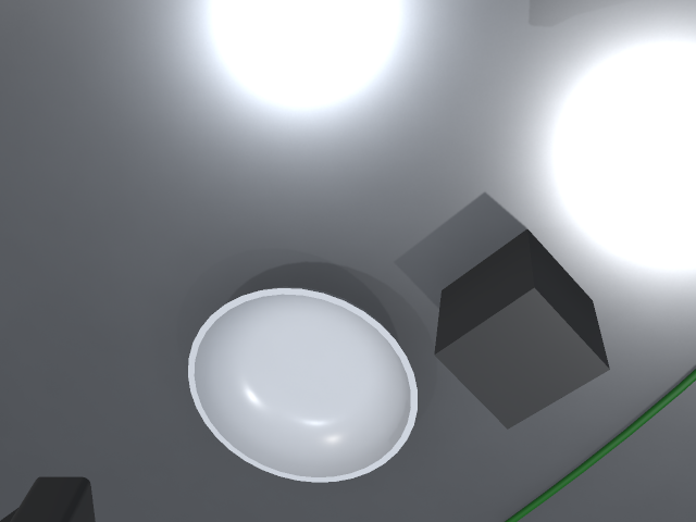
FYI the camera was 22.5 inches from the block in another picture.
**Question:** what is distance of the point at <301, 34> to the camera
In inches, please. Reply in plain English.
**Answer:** Roughly 11.4 inches.

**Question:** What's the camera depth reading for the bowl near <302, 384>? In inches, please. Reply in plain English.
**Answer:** 14.1 inches or so.

